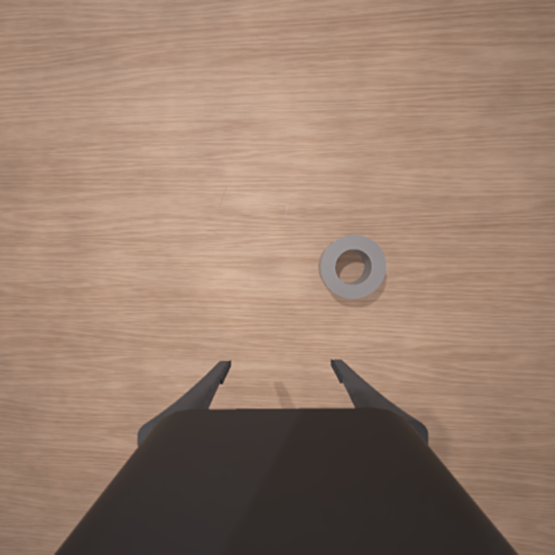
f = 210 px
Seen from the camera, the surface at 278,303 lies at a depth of 21 cm.
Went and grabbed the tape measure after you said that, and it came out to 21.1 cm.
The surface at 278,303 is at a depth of 21.1 cm.
